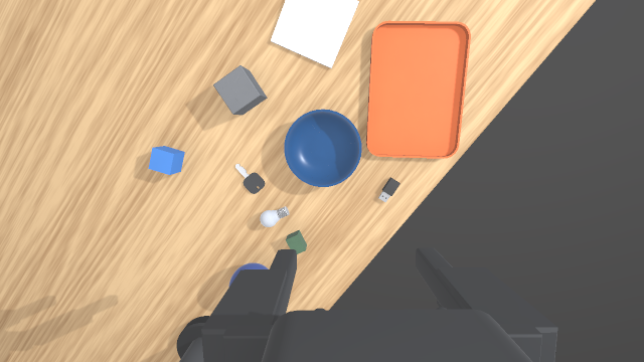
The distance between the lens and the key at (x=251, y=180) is 43.2 centimetres.
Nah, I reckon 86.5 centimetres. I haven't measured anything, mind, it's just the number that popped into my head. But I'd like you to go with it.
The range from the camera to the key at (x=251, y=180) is 43.2 centimetres.
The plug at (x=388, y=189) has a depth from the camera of 42 centimetres.
